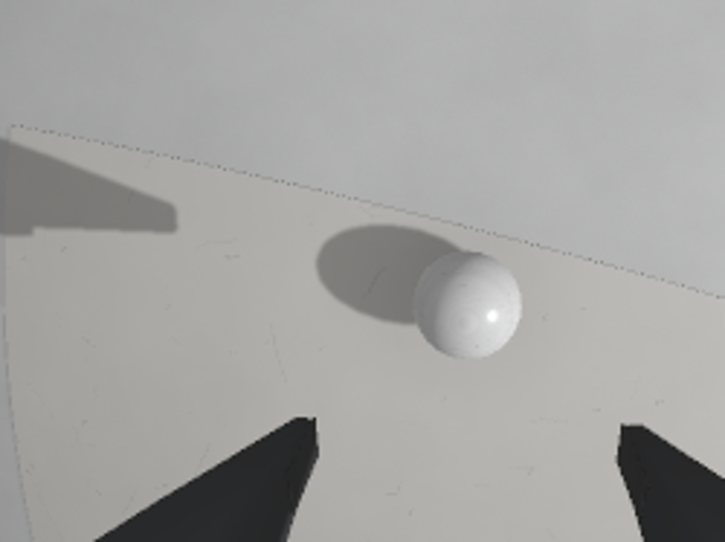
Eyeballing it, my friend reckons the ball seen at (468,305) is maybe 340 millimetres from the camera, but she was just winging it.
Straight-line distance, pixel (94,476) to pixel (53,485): 37 millimetres.
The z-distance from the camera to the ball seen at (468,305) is 201 millimetres.
